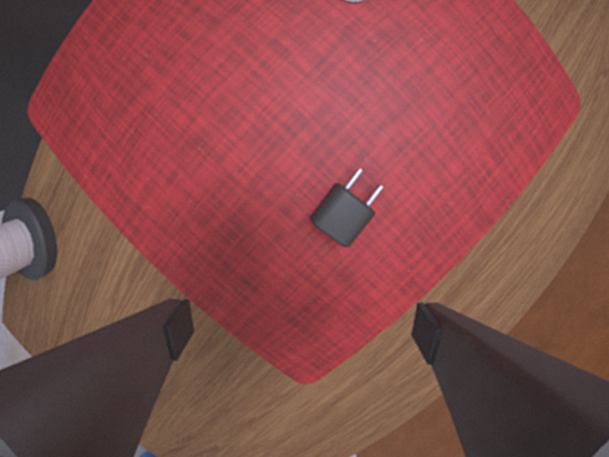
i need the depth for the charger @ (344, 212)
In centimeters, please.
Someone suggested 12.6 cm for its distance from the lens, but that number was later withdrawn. 19.8 cm
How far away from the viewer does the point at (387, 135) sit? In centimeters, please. 20.5 cm
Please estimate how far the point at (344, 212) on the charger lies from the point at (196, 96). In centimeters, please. 14 cm
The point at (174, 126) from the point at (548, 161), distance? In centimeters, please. 32.6 cm
